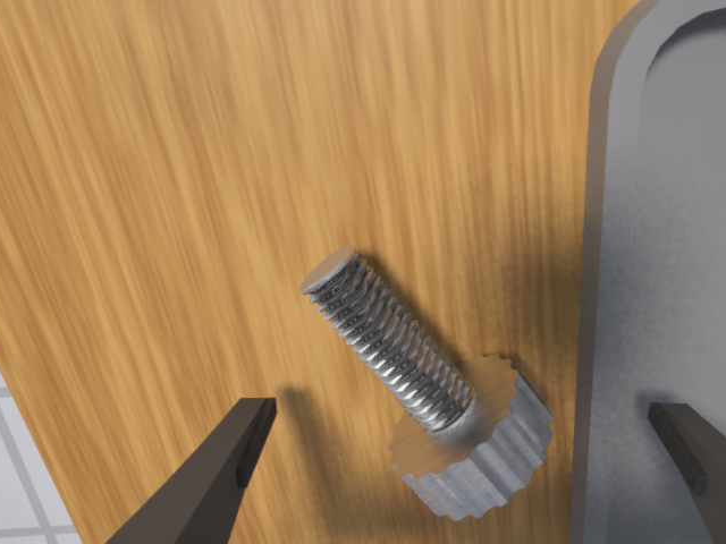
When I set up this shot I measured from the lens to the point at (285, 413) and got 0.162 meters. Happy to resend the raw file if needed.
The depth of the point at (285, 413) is 0.162 meters.
